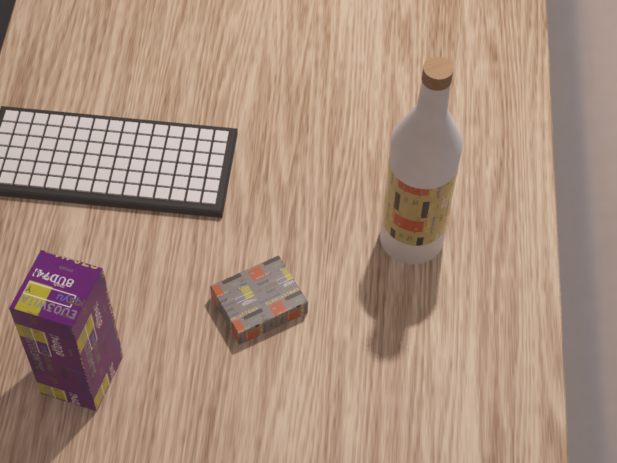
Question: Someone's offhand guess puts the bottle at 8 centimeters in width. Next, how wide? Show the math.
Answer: Depth ≈ 128.4 cm
Edges: (389, 154), (457, 165)
Apparent size = √((457 - 389)² + (165 - 154)²) = 69 px
Focal length ≈ 1210 px
Actual size = depth × apparent size / focal length = 128.4 × 69 / 1210 = 7.3 cm
